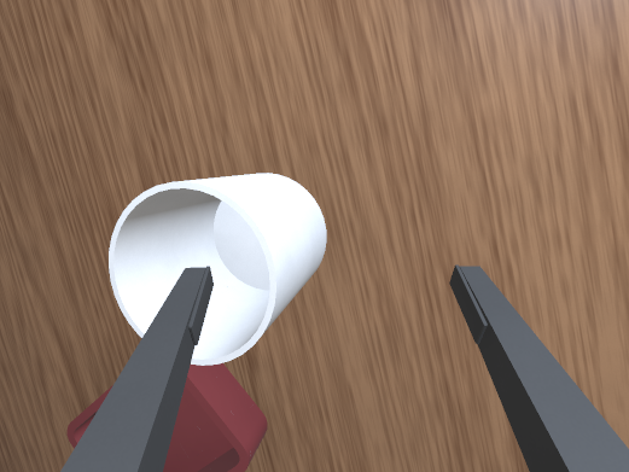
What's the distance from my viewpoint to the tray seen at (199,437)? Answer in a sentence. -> It's roughly 31.2 centimetres from the lens.
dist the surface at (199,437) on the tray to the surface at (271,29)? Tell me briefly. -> roughly 31.6 centimetres
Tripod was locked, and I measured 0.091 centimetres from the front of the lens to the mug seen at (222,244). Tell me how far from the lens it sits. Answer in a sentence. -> Roughly 27 centimetres. The 0.091 centimetres figure must have the wrong number or unit.
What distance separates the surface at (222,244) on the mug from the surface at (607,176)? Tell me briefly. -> About 24.1 centimetres apart.
